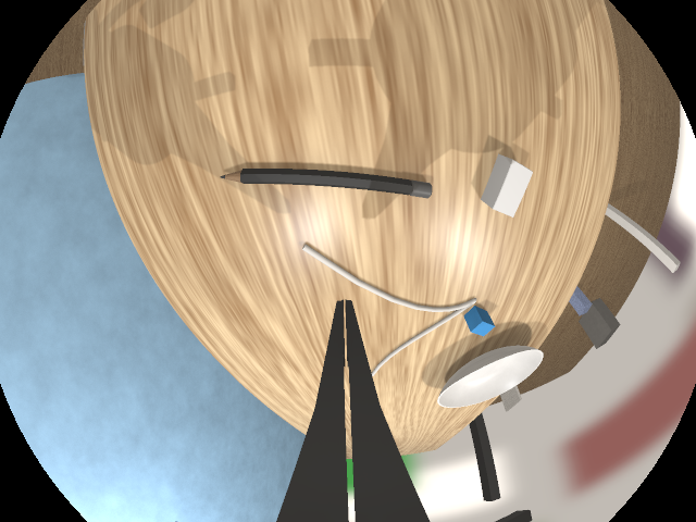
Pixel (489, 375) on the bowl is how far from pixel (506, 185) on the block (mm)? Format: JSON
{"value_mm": 357}
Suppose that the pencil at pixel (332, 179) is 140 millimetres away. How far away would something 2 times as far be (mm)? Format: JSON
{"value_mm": 280}
